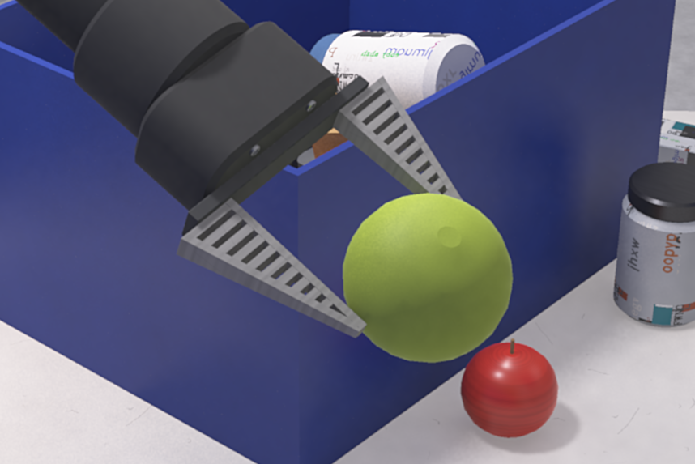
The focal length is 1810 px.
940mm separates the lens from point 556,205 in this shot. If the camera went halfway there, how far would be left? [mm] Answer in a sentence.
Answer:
It works out to 470 millimetres.
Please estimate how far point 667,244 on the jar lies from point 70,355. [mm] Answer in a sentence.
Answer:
It comes to 312 millimetres.
